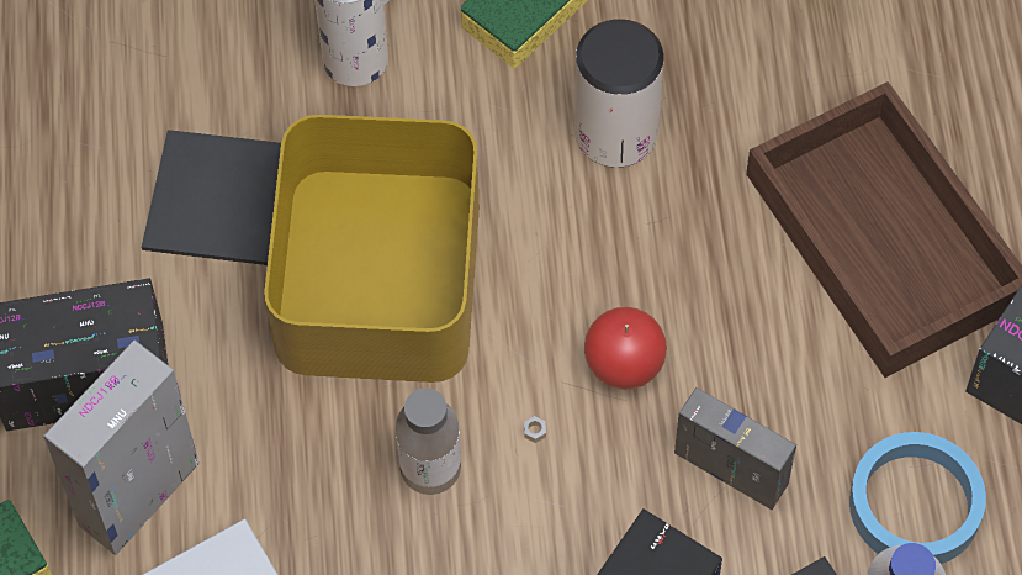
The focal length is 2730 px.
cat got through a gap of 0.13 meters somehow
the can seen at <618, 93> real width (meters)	0.06
